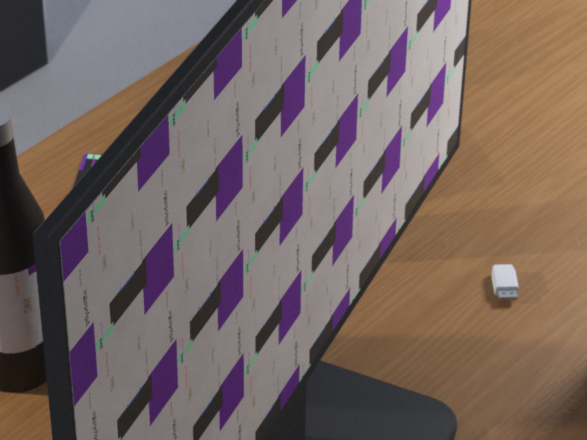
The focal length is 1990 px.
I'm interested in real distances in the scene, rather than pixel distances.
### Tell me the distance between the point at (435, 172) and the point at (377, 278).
Going straight from the point at (435, 172) to the point at (377, 278) covers 11.5 centimeters.

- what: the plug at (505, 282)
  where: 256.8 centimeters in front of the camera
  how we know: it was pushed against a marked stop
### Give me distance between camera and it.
The camera sees the plug at (505, 282) at a depth of 256.8 centimeters.

